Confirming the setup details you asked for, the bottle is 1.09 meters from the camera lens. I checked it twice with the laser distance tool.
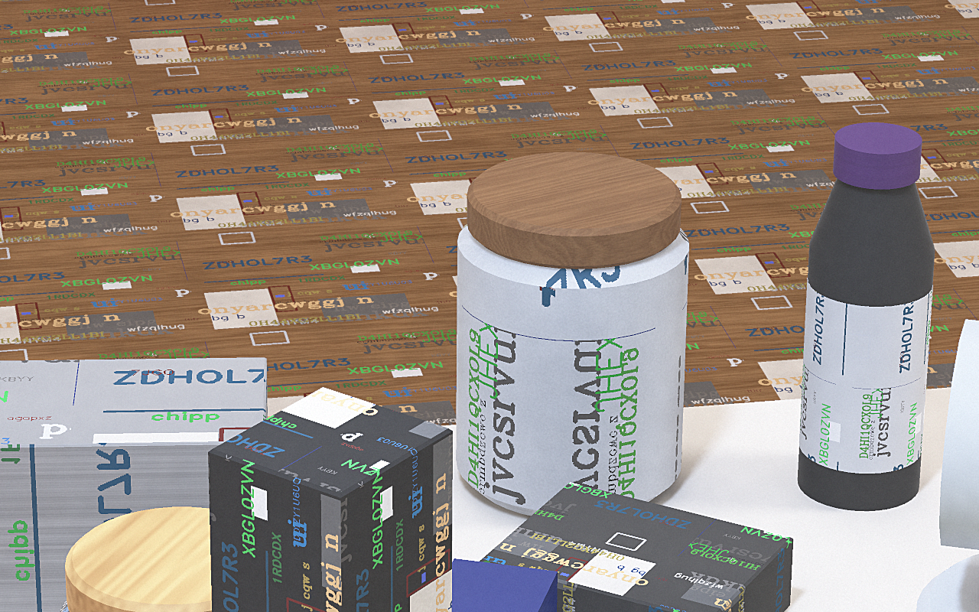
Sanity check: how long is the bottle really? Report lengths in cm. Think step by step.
Depth ≈ 109.0 cm (as stated)
Opposite edges: (857, 510), (878, 122)
Apparent size = √((878 − 857)² + (510 − 122)²) = 389 px
Focal length ≈ 3550 px
Actual size = depth × apparent size / focal length = 109.0 × 389 / 3550 = 11.9 cm
